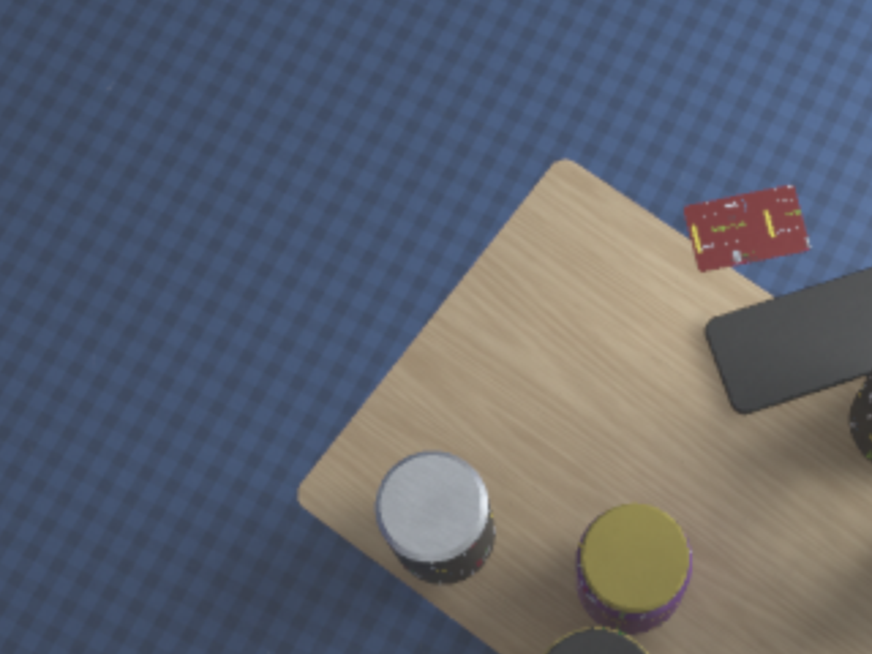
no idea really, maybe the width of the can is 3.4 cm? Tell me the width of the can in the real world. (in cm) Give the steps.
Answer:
Distance ≈ 107.0 cm
Opposite edges: (393, 546), (484, 486)
Size in pixels = √((484 - 393)² + (546 - 486)²) = 109 px
Focal length ≈ 1650 px
Physical size = distance × size in pixels / focal length = 107.0 × 109 / 1650 = 7.1 cm
